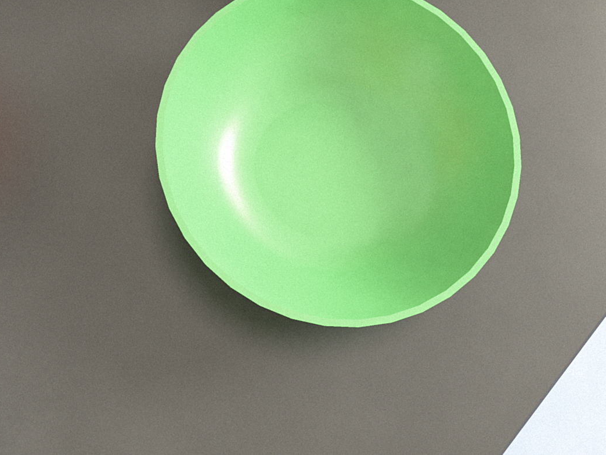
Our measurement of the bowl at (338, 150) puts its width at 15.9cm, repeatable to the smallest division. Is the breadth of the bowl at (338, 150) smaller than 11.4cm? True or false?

False

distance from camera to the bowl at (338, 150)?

It's 43.2cm away.

